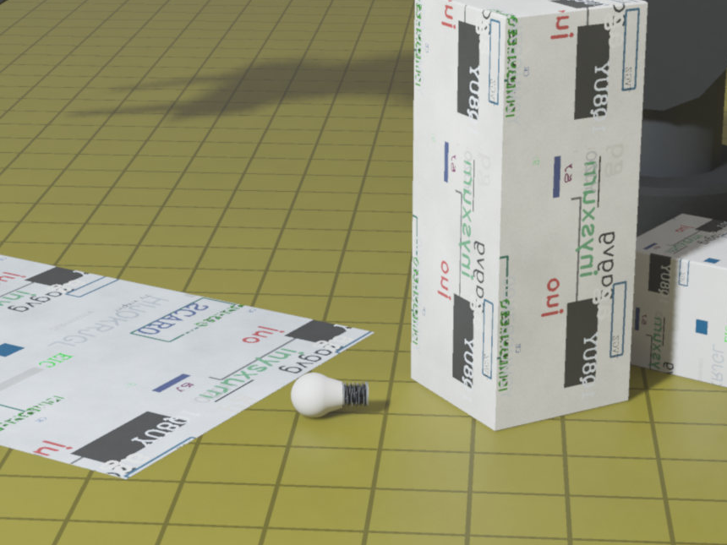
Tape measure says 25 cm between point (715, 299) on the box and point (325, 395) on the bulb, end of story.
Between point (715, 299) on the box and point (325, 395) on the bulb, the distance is 25 cm.
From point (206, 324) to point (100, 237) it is 22.1 cm.
